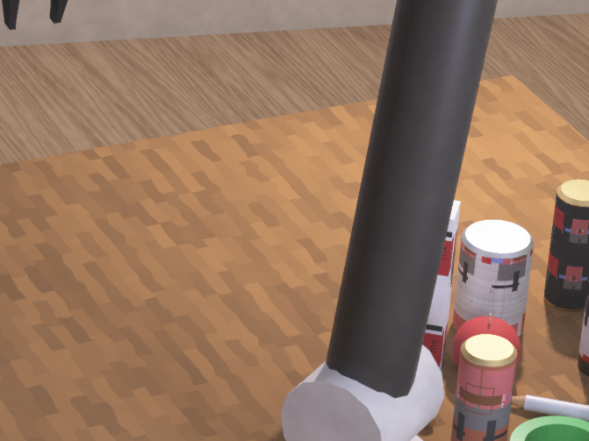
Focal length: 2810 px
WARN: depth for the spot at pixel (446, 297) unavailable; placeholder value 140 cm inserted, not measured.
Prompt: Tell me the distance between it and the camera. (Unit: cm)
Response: approx. 276 cm

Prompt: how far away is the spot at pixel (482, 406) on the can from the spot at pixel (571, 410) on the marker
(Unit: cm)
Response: approx. 17 cm

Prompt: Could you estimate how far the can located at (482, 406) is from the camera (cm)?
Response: approx. 262 cm

